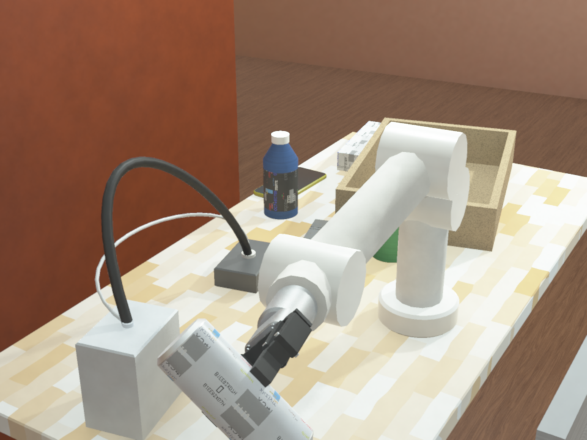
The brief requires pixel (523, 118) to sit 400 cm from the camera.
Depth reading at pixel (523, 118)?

440.5 cm

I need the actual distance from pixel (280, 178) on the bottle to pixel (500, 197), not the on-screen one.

36.4 cm

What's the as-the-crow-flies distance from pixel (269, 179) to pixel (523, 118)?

323.5 cm

